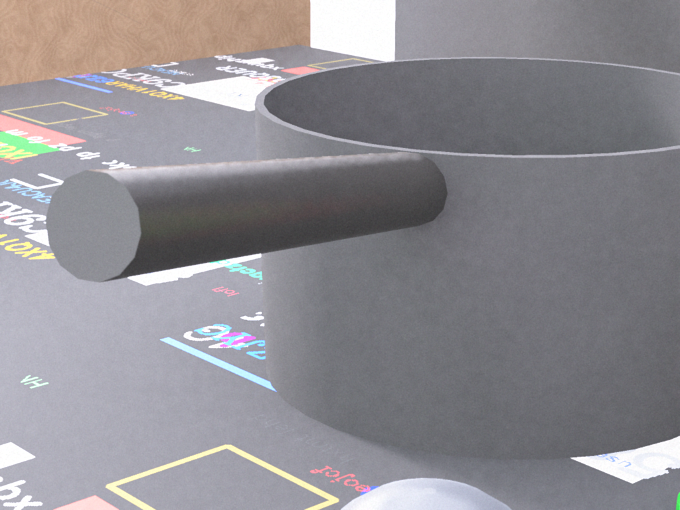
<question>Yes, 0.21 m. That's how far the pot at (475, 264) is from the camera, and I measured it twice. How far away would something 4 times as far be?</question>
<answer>0.84 m</answer>
